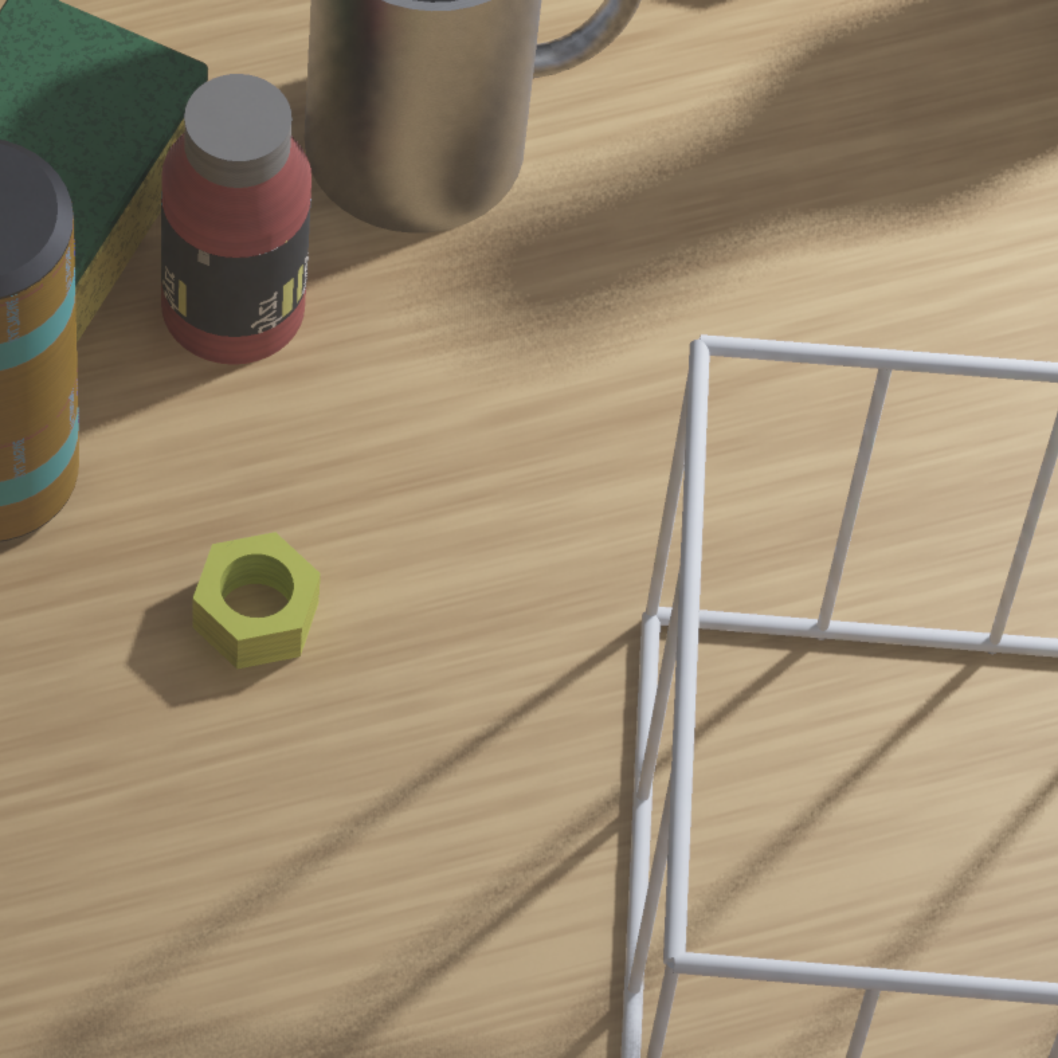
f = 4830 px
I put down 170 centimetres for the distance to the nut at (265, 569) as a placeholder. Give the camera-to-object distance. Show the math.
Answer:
True size ≈ 3.4 cm
Endpoints: (199, 580), (312, 619)
Size in the image = √((312 - 199)² + (619 - 580)²) = 120 px
Distance from the camera = focal length × true size / size in the image = 4830 × 3.4 / 120 = 136.8 cm
